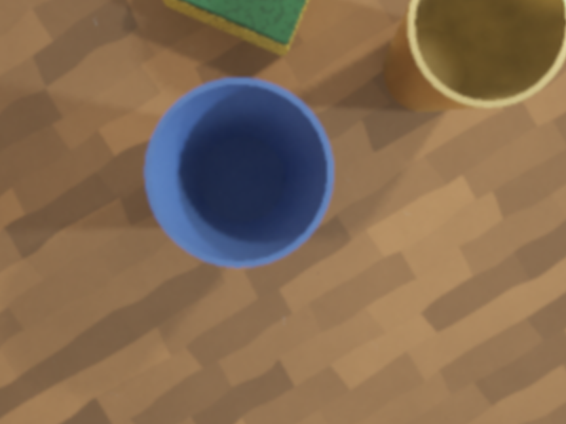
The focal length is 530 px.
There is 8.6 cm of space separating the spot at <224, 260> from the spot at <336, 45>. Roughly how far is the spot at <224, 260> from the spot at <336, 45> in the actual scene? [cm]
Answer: 8.6 cm
